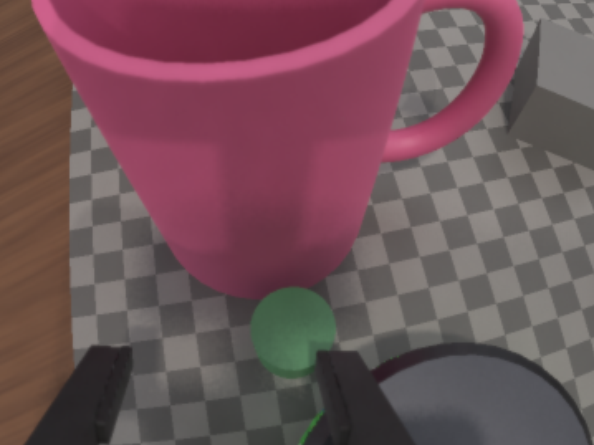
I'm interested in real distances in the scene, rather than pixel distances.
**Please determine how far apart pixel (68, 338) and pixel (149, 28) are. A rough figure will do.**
Roughly 10 cm.

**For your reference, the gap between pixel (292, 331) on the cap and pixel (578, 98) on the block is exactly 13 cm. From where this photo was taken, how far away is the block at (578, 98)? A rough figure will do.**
Roughly 16 cm.

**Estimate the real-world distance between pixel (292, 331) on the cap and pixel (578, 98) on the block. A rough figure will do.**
13 cm.

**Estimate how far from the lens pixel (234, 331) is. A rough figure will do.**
Roughly 16 cm.

